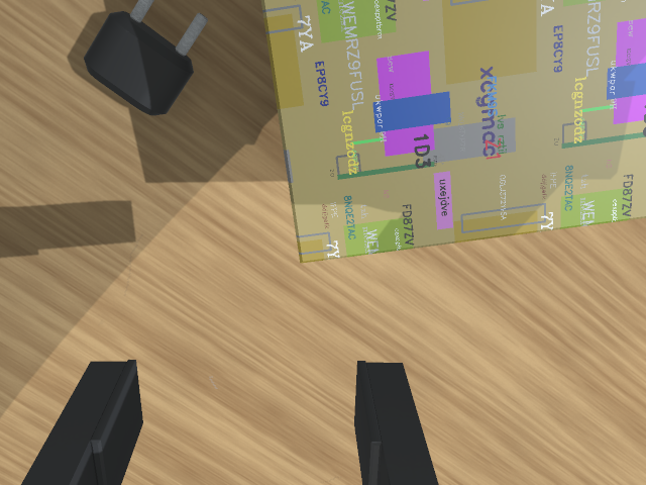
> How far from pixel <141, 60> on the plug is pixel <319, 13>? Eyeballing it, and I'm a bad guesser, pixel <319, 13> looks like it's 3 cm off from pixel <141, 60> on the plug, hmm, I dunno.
Around 9.1 cm.
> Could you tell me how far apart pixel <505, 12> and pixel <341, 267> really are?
That's roughly 13.7 cm.
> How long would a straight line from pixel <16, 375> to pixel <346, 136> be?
It's about 20.9 cm.
